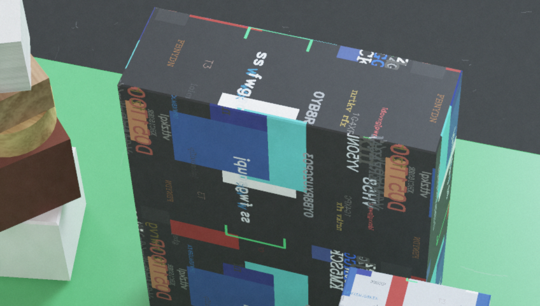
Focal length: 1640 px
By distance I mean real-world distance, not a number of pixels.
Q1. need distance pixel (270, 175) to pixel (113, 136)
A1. 266 millimetres

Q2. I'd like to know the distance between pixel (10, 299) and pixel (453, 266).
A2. 276 millimetres

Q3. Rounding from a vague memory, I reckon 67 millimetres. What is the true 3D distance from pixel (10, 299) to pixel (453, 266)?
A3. 276 millimetres

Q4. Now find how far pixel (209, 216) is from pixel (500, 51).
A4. 1125 millimetres

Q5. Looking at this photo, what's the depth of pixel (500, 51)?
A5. 1972 millimetres

